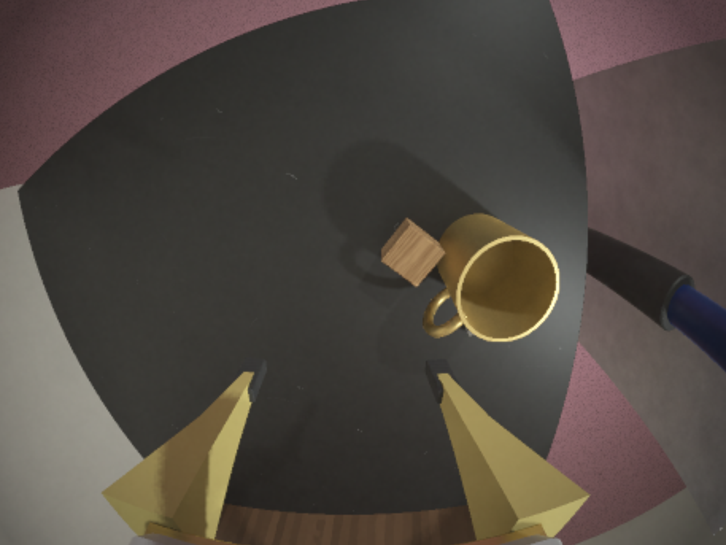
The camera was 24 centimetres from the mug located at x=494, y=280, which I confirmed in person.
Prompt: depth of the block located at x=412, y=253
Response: roughly 20.8 centimetres

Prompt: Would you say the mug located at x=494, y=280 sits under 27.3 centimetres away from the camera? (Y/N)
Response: Y

